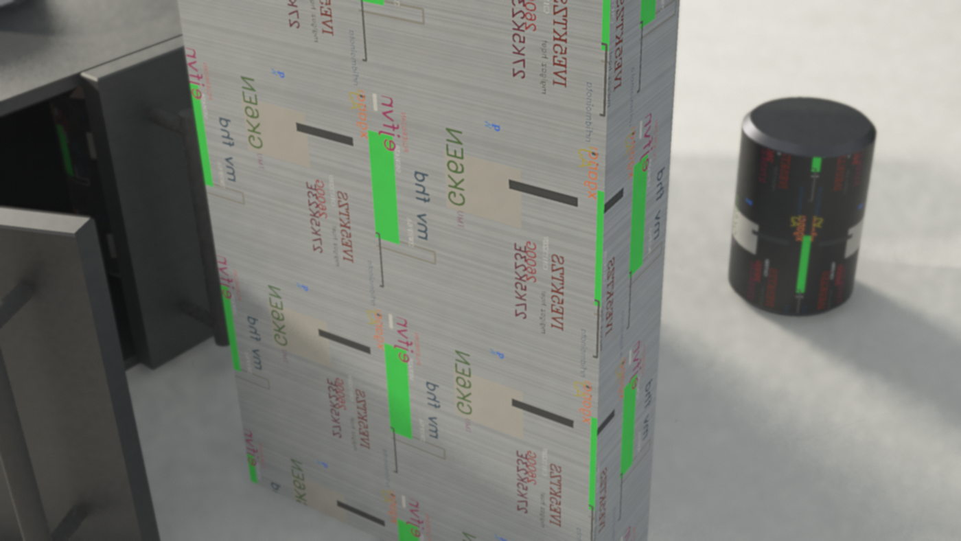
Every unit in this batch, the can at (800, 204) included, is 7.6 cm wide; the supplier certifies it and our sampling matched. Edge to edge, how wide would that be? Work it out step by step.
Actual size = 7.6 cm (given)
There's nothing to calculate: the width is 7.6 cm.
